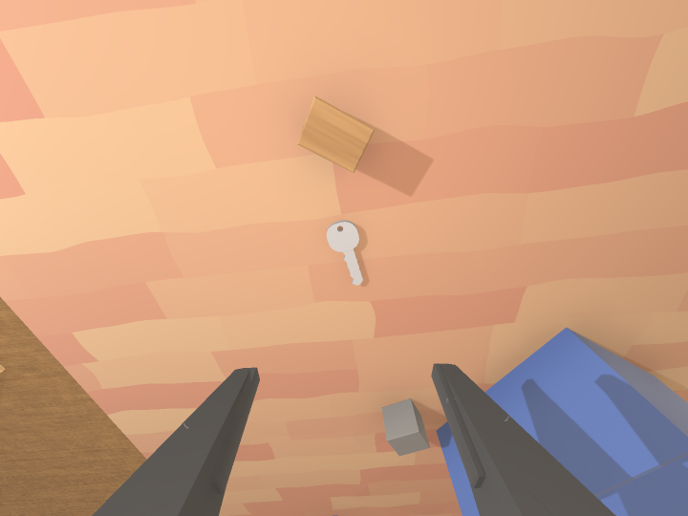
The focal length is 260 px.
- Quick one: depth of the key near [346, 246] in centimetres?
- Roughly 17.1 cm
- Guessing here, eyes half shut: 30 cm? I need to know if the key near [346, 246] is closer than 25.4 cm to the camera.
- Yes
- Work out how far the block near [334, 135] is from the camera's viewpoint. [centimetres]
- Roughly 12.5 cm
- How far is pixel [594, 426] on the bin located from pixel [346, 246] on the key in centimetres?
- Roughly 20.3 cm
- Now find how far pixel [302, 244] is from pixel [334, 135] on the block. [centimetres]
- Roughly 7.4 cm
